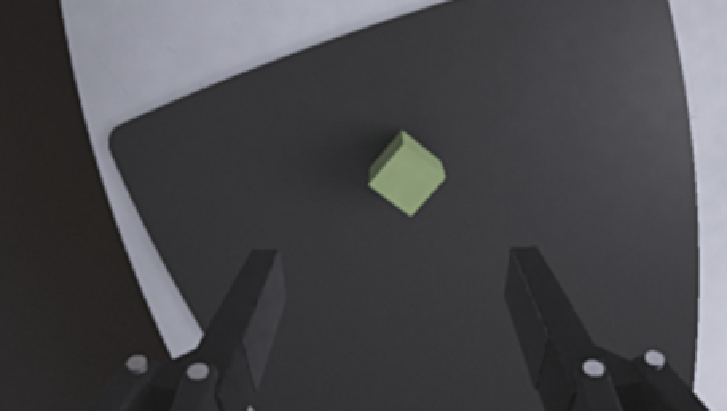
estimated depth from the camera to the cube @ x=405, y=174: 21.7 cm
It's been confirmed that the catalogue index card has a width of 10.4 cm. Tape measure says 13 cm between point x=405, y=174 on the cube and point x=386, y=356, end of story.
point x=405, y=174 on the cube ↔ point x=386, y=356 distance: 13 cm
